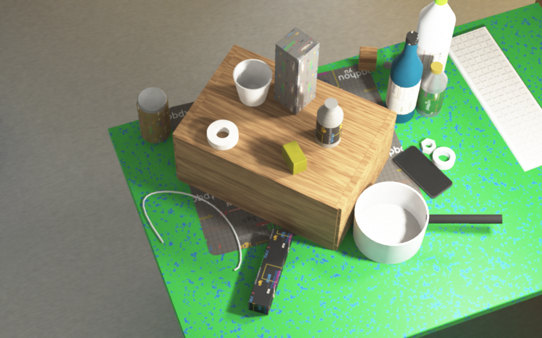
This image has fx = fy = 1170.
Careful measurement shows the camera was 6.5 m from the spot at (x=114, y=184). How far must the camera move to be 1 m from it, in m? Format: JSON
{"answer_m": 5.5}
